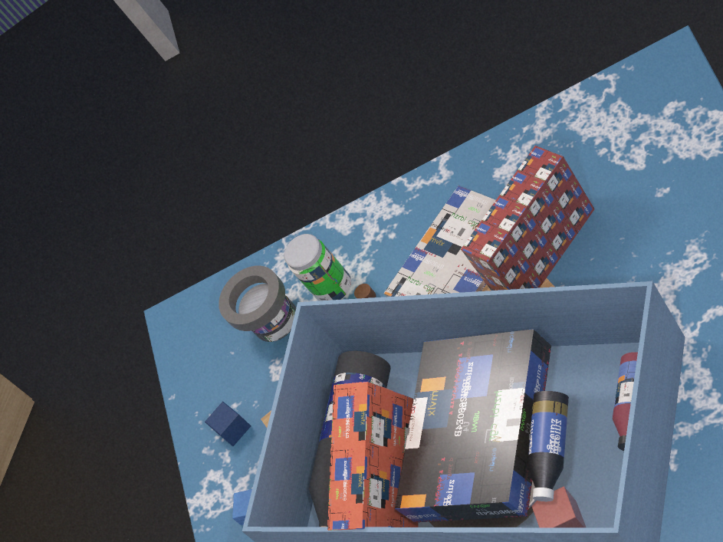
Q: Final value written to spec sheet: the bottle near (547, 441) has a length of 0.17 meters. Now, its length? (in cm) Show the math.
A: Real size ≈ 17.0 cm (as stated)
So the length is 17.0 cm.
